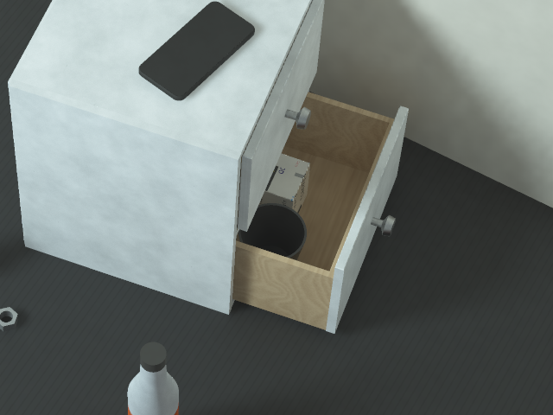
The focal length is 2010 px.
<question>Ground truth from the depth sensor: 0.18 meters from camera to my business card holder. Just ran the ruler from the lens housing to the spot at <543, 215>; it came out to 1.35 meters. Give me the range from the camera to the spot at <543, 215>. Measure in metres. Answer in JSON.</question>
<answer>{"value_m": 1.35}</answer>
